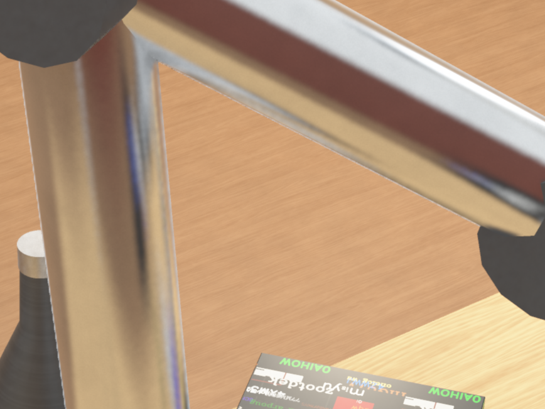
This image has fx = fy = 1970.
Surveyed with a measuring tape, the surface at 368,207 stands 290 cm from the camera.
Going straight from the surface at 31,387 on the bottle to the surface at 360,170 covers 173 cm.
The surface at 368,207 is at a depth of 290 cm.
